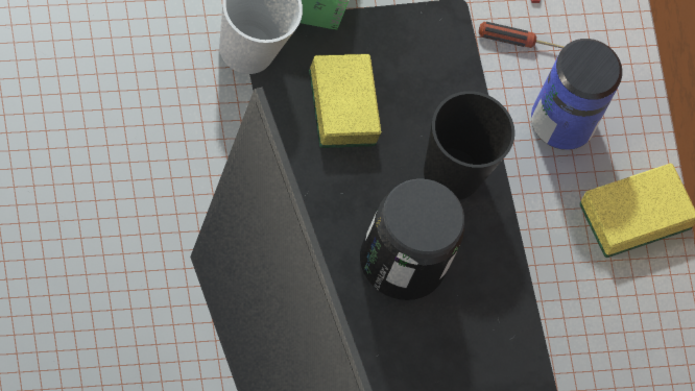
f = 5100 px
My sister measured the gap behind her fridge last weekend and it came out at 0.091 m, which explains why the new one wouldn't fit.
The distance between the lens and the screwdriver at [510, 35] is 5.1 m.
